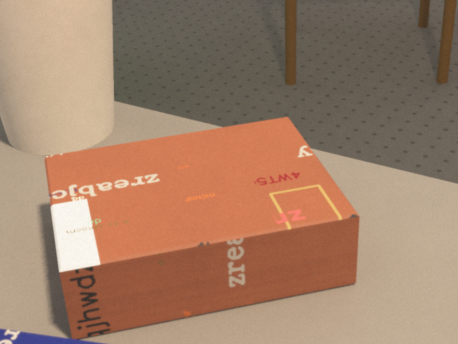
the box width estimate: 9 centimetres.
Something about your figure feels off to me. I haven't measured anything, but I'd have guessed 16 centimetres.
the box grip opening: 9 centimetres.
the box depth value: 25 centimetres.
